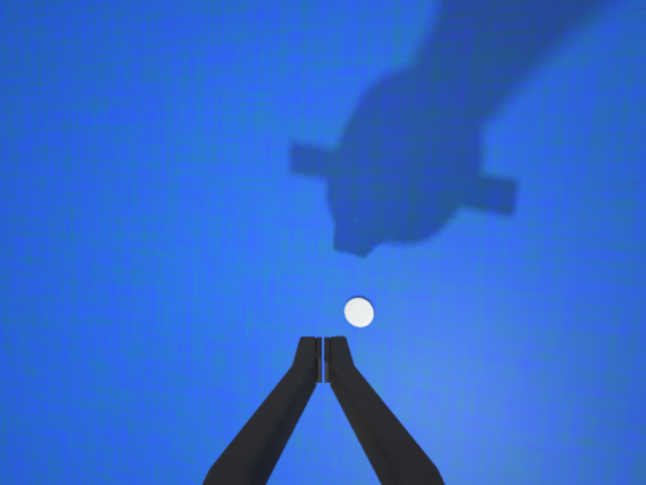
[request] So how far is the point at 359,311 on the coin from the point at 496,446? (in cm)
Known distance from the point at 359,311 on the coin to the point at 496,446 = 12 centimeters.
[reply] 12 centimeters
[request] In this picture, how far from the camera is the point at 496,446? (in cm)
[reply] 22.7 centimeters
